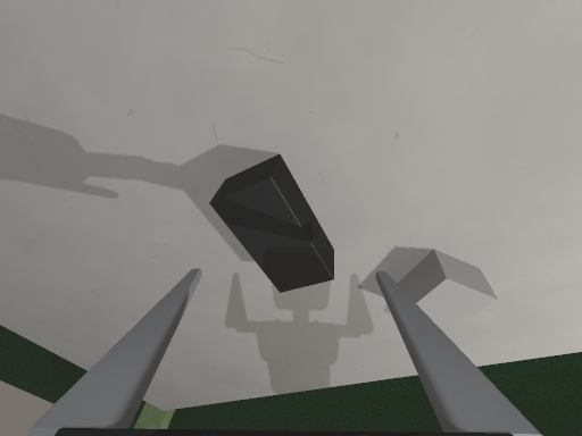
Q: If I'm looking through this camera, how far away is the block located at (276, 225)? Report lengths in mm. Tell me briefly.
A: 151 mm.
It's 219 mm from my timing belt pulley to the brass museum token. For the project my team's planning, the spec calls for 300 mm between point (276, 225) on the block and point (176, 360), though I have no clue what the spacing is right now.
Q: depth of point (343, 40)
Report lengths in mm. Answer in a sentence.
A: It's roughly 121 mm from the lens.
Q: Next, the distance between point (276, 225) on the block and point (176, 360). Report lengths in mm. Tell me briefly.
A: 288 mm or so.
